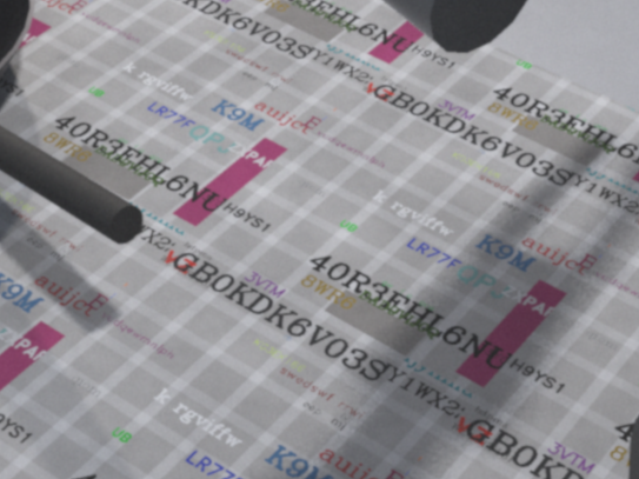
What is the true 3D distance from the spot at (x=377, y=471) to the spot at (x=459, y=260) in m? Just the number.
0.159
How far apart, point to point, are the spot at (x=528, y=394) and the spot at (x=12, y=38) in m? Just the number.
0.402
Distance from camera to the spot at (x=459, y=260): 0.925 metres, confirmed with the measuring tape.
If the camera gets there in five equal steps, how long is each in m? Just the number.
0.185
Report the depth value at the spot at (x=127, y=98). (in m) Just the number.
1.018
